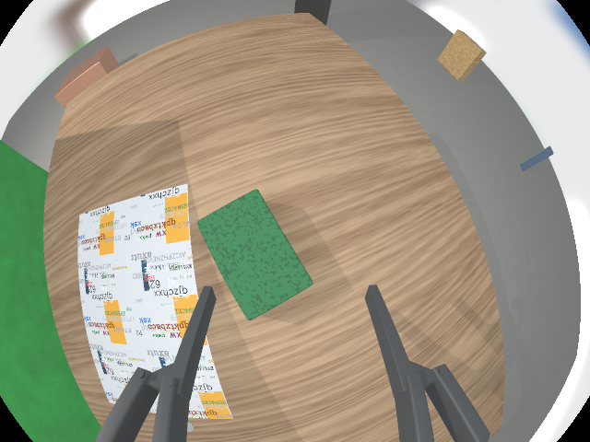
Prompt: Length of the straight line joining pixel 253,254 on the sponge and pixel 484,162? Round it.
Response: 185 cm

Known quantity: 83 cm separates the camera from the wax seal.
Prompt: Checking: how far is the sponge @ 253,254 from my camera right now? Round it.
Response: 19 cm

